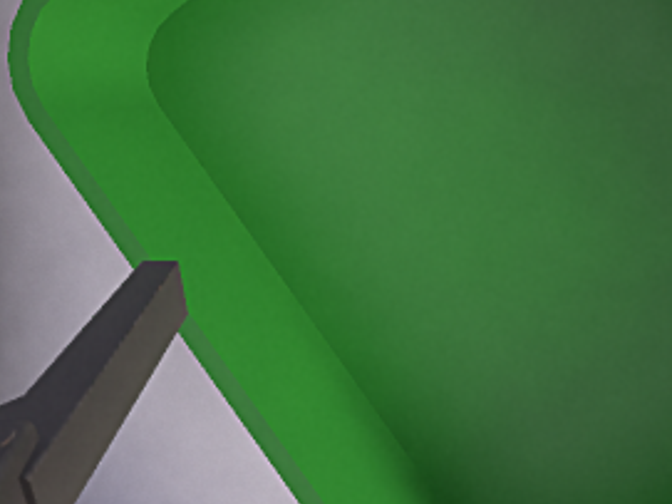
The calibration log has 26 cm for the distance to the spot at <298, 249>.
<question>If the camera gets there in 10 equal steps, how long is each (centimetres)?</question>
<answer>2.6 cm</answer>
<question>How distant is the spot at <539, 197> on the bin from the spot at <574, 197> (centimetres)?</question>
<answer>1.1 cm</answer>
